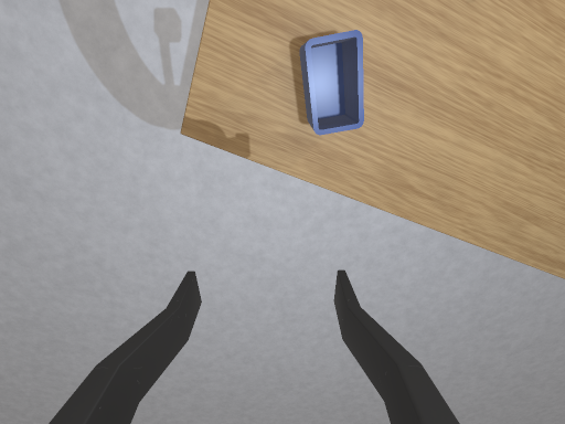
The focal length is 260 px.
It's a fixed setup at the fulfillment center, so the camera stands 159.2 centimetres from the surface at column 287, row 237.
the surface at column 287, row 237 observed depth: 159.2 centimetres
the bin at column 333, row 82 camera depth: 46 centimetres
